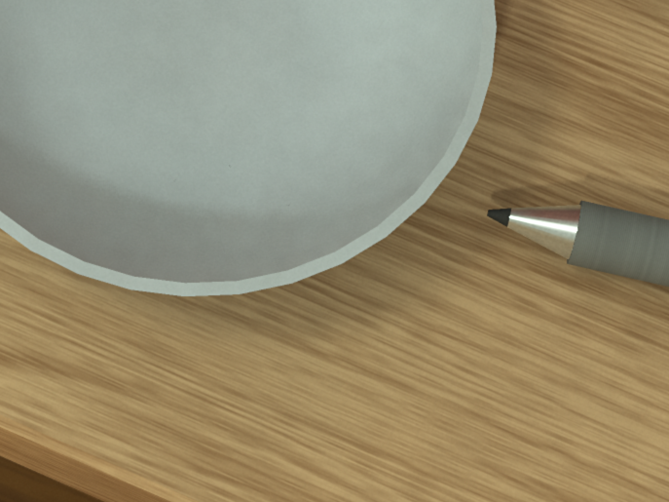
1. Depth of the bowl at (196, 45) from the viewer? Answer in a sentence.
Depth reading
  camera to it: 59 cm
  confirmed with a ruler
The camera is 59 cm from the bowl at (196, 45).
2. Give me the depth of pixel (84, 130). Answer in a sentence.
The depth is 58.1 cm.
